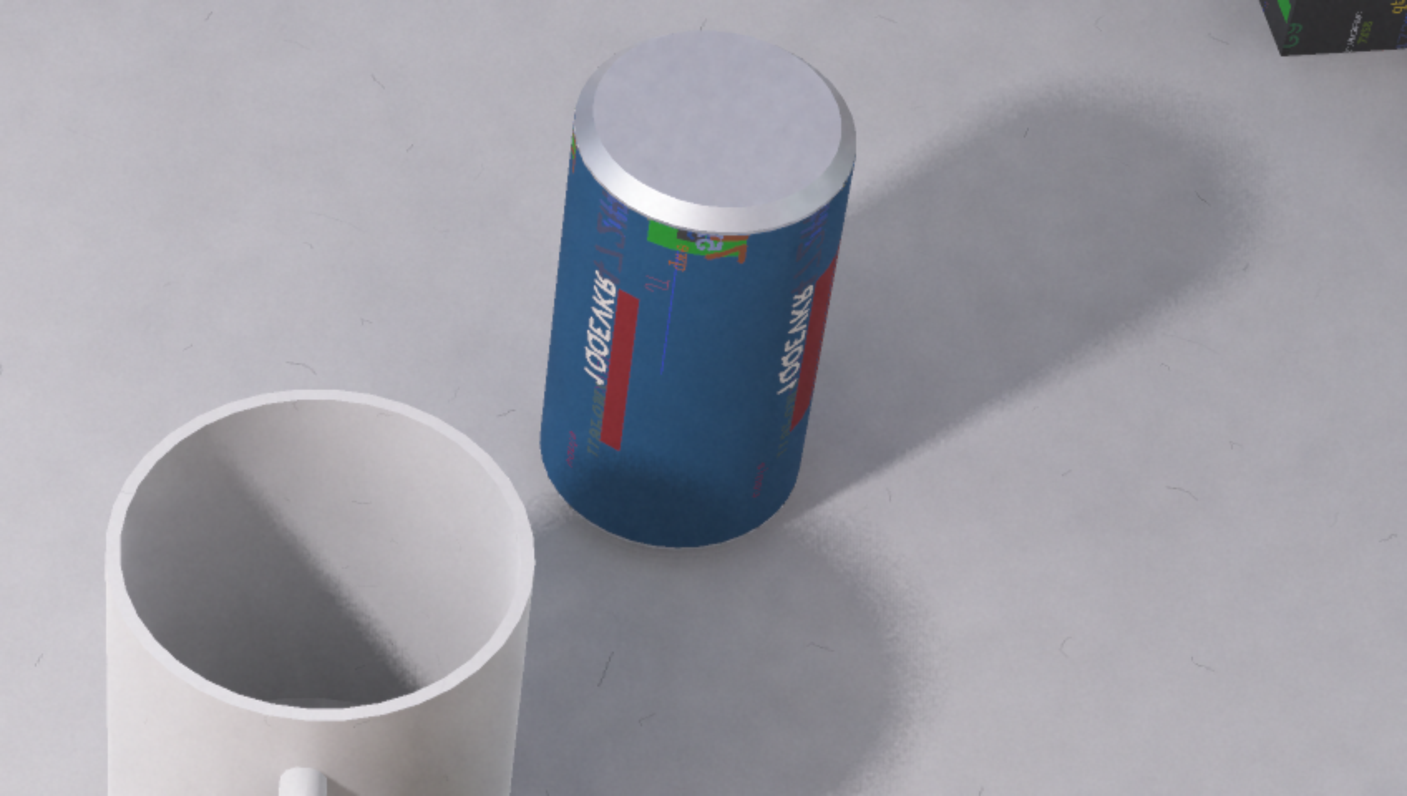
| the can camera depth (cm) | 96.5 |
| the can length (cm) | 13.2 |
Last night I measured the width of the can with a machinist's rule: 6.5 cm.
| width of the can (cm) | 6.5 |
